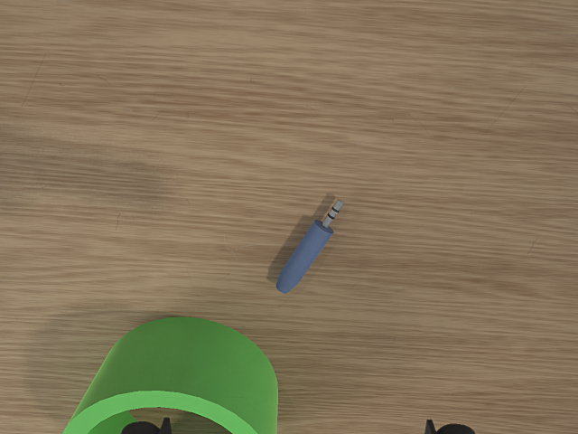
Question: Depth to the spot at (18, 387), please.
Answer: 23.2 cm.

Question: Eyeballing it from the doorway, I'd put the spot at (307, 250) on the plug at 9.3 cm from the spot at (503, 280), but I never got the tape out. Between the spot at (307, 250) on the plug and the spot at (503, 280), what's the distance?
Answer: Estimated: 9.5 cm.

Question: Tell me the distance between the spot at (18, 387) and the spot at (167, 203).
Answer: That's roughly 13.7 cm.

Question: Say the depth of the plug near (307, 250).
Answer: 18.9 cm from the camera.

